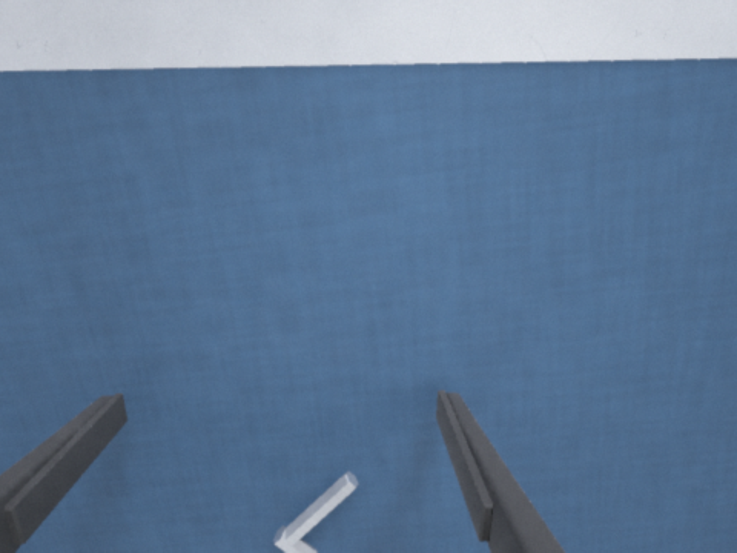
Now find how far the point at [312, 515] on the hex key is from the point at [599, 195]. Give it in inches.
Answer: approximately 5 inches
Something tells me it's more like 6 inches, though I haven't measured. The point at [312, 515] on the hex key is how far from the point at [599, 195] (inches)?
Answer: approximately 5 inches
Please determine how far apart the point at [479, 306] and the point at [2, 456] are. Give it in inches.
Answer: approximately 7 inches
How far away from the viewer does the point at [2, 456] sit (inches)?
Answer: approximately 5 inches
